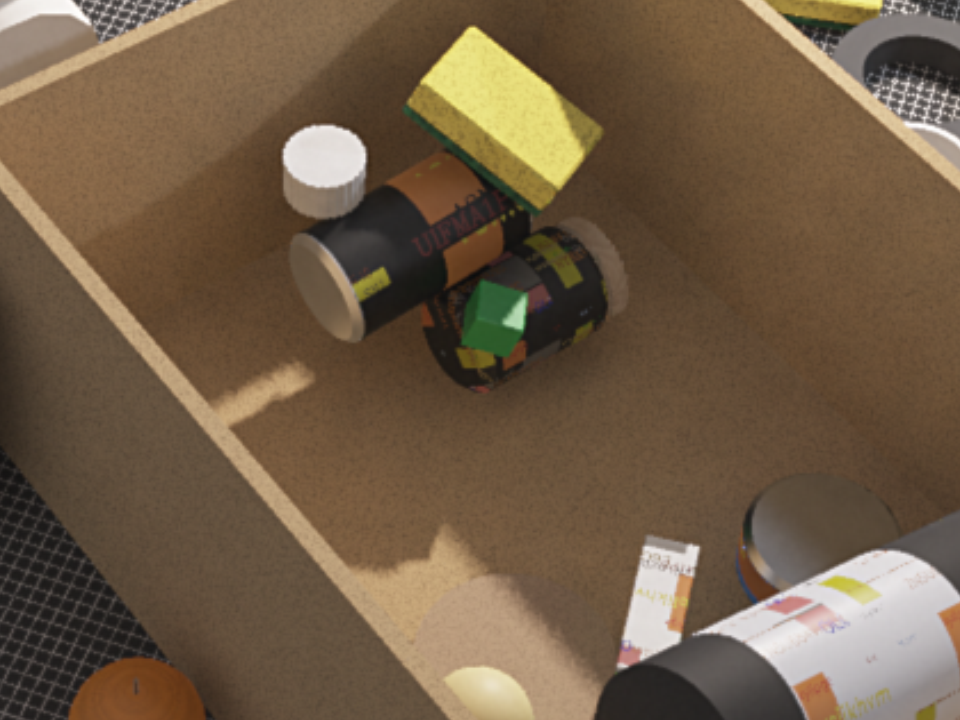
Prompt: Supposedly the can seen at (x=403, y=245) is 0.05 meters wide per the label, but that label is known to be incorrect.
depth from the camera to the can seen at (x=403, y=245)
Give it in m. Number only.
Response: 1.52

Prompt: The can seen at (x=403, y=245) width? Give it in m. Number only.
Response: 0.06

